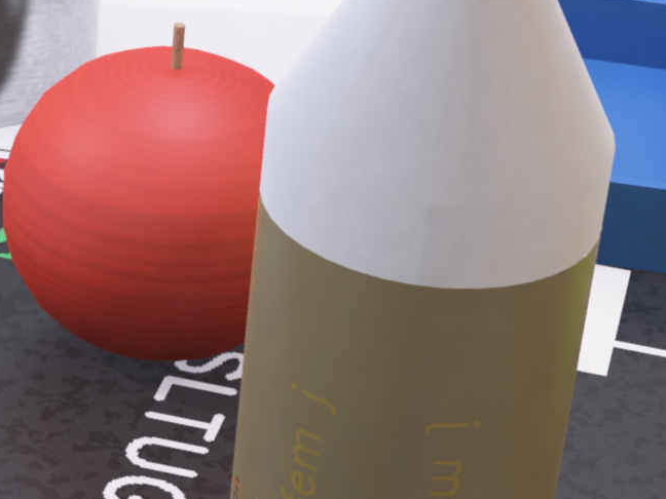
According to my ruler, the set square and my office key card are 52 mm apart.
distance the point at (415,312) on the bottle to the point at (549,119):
39 mm
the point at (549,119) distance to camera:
414 mm
